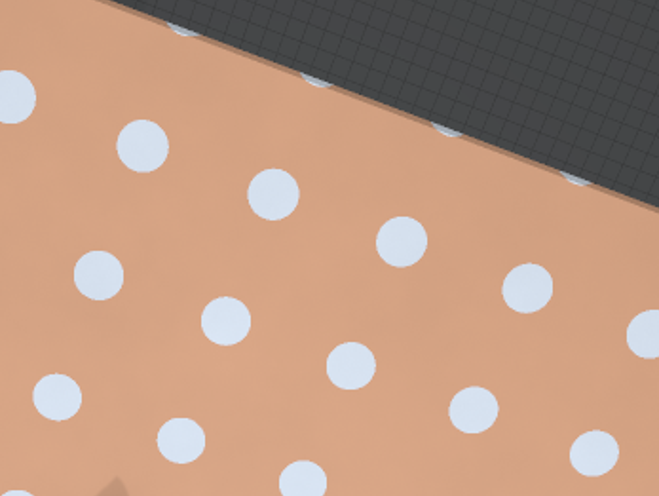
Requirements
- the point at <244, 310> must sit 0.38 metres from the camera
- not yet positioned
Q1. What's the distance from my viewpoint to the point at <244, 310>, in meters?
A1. 0.337 metres

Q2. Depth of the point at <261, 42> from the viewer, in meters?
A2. 1.213 metres

